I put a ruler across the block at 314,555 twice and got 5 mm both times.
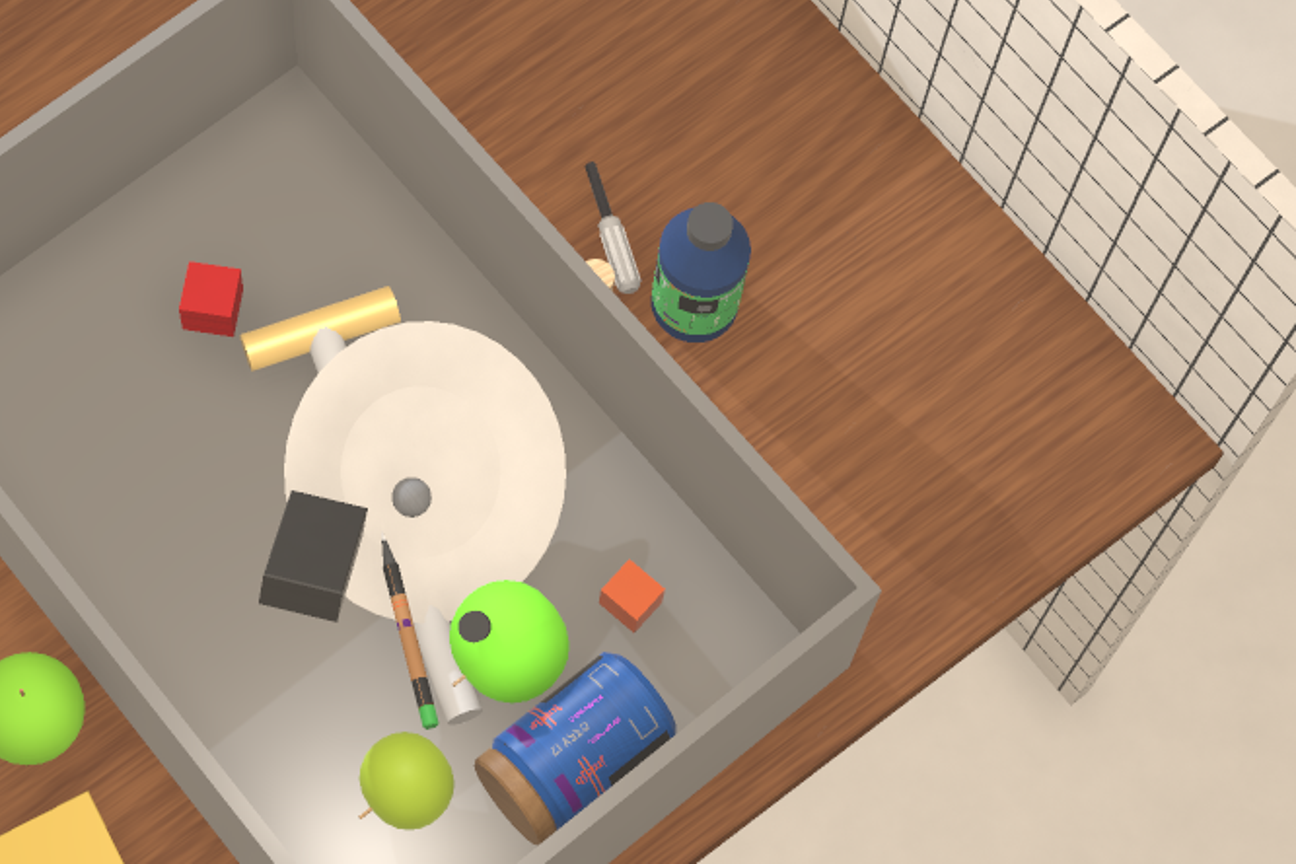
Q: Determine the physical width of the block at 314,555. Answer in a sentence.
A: It looks closer to 5 centimetres, so I'd double-check that 5 mm.
